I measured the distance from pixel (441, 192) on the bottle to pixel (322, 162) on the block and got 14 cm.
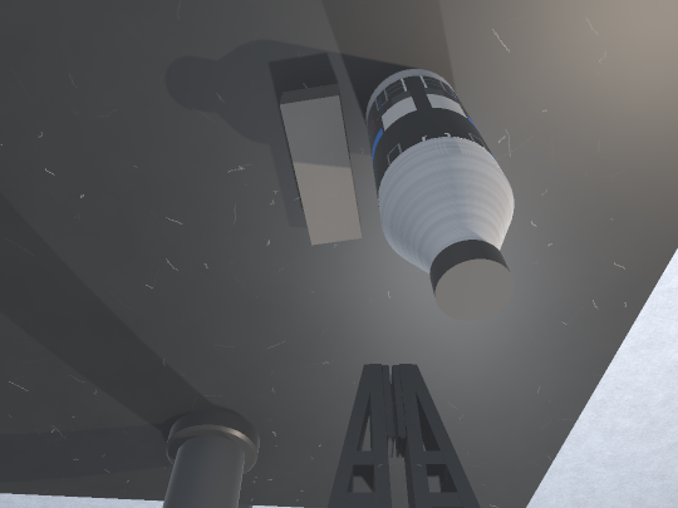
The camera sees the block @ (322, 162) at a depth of 34 cm.
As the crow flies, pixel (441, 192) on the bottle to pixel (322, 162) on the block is 14 cm.
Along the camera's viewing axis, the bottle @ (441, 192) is 22 cm out.
